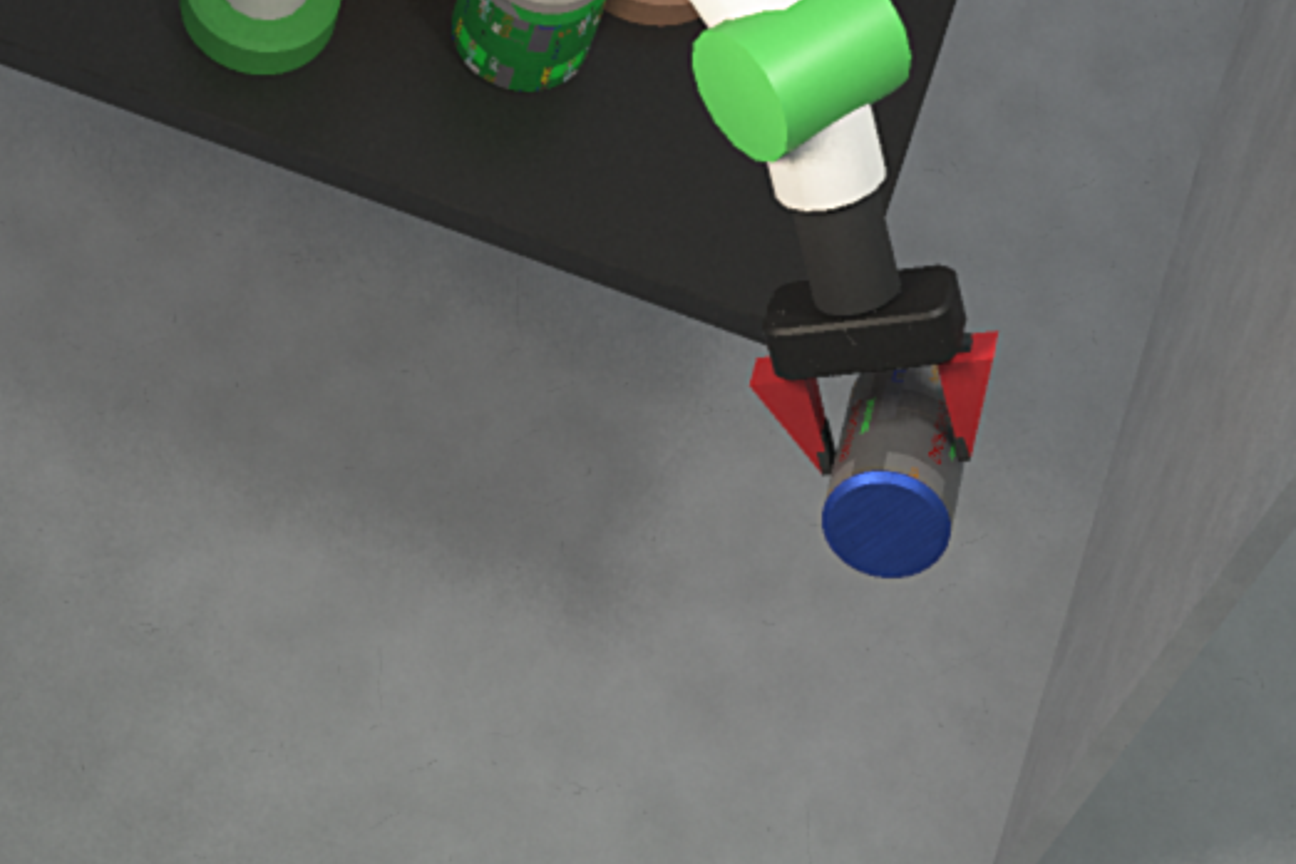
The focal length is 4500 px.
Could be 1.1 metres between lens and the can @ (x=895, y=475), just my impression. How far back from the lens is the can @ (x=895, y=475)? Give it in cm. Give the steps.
Physical size ≈ 6.4 cm
Edges: (836, 457), (960, 482)
Apparent size = sqrt((960 - 836)^2 + (482 - 457)^2) = 126 px
Depth = focal length * physical size / apparent size = 4500 * 6.4 / 126 = 228.6 cm
